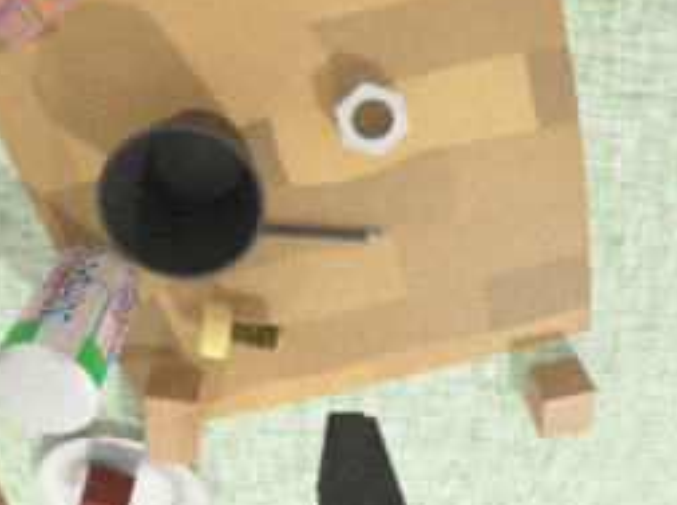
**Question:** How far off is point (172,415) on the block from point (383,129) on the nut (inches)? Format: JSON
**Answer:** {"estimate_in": 9.7}

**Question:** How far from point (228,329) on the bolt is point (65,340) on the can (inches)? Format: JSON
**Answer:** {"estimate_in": 4.6}

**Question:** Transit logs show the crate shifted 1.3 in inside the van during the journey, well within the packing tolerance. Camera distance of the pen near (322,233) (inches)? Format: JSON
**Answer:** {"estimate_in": 15.5}

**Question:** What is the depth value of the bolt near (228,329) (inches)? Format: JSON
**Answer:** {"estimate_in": 15.4}

